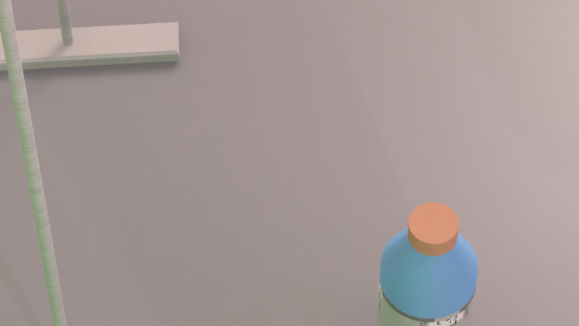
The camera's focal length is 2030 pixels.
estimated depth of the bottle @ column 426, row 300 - 1.22 m
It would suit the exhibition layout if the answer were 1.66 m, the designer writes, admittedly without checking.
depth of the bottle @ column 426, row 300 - 1.22 m
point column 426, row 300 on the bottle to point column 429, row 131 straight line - 0.23 m
